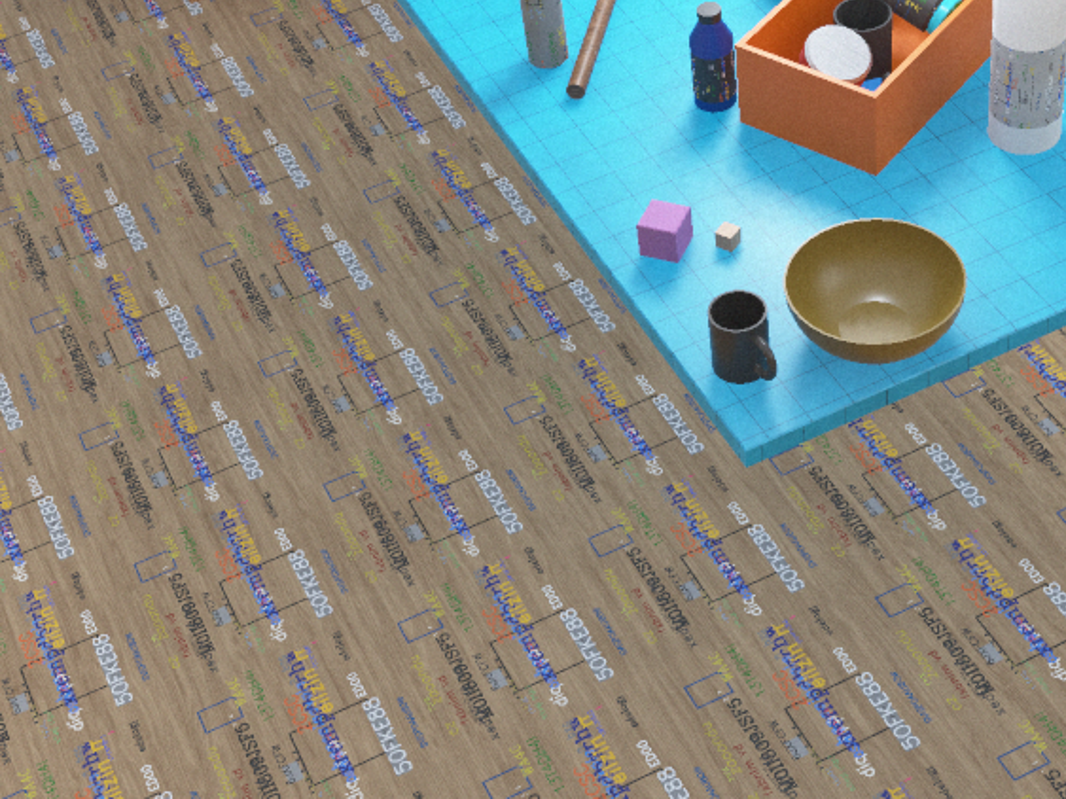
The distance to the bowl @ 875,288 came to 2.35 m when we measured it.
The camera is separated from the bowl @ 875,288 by 2.35 m.
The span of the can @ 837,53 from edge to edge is 0.08 m.
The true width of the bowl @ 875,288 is 0.2 m.
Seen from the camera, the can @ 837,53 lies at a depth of 2.51 m.
